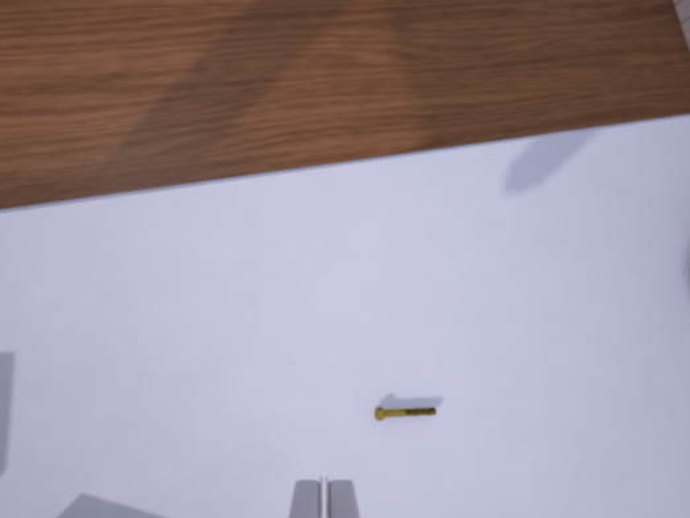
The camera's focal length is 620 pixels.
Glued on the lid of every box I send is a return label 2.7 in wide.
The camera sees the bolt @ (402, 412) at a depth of 9.6 in.
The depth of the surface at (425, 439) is 9.8 in.
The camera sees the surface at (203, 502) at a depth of 8.5 in.
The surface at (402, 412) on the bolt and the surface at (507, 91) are 49.3 in apart.
